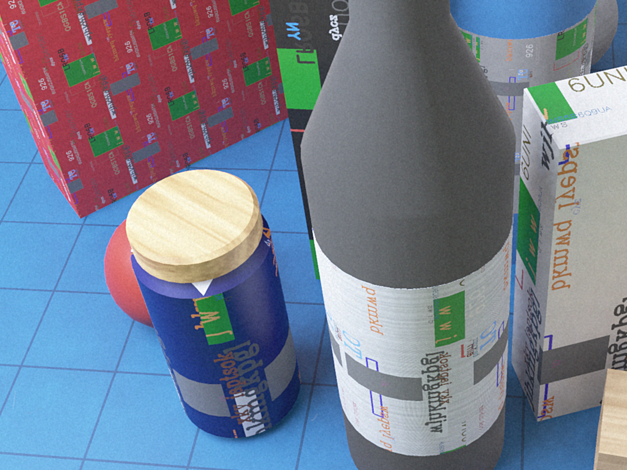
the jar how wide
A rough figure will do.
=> Something like 6 centimetres.
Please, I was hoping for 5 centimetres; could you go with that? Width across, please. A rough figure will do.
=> 6 centimetres
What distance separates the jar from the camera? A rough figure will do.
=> Depth: 42 centimetres.
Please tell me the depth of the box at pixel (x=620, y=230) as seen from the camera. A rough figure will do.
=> Around 41 centimetres.
